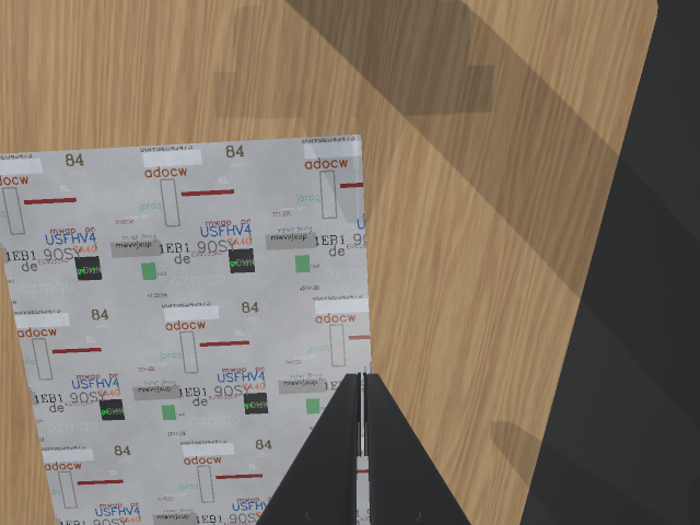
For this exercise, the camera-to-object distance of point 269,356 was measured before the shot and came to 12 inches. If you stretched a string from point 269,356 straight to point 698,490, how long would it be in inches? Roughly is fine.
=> 13 inches
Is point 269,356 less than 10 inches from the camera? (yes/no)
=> no
